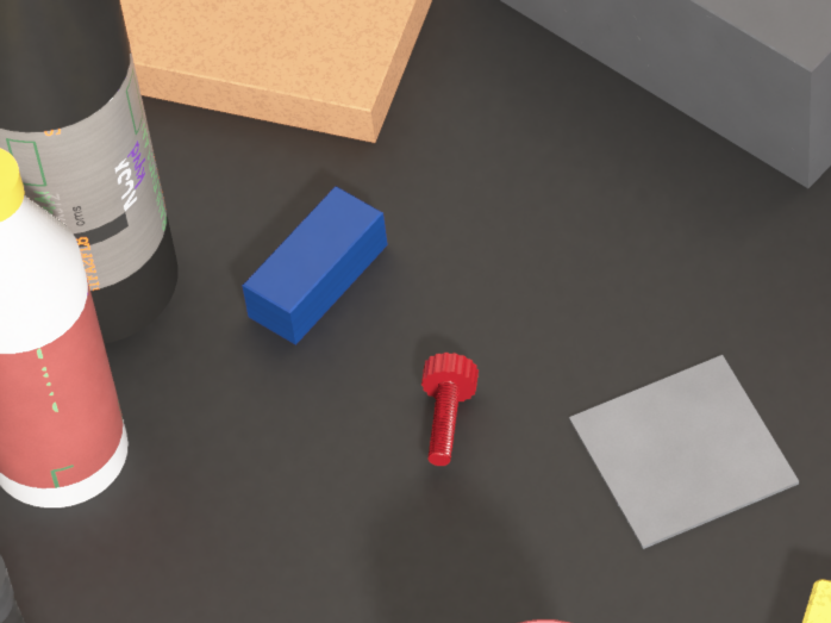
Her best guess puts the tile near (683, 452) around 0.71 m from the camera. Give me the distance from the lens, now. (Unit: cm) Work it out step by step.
Real span ≈ 7.5 cm
Edges: (605, 483), (760, 418)
Apparent span = √((760 - 605)² + (483 - 418)²) = 168 px
Focal length ≈ 3650 px
Depth = focal length × real span / apparent span = 3650 × 7.5 / 168 = 162.9 cm
